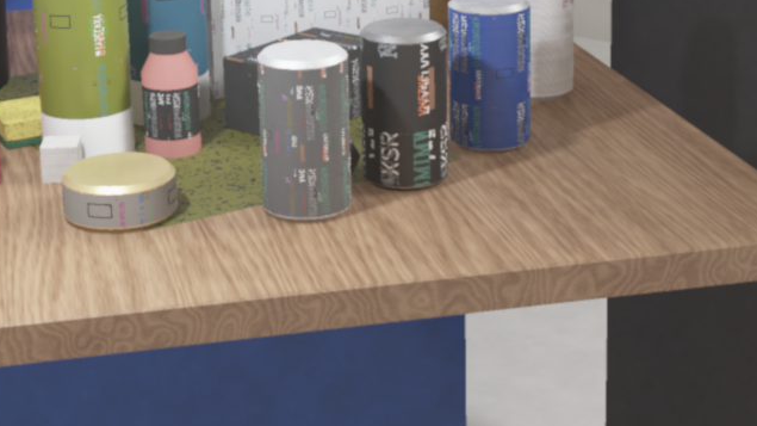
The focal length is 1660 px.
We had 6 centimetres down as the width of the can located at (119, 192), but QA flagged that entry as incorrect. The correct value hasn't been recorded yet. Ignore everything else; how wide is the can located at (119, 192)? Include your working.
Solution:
Distance from the camera ≈ 121.6 cm
Opposite edges: (62, 196), (175, 188)
Apparent span = √((175 - 62)² + (196 - 188)²) = 113 px
True span = distance from the camera × apparent span / focal length = 121.6 × 113 / 1660 = 8.3 cm
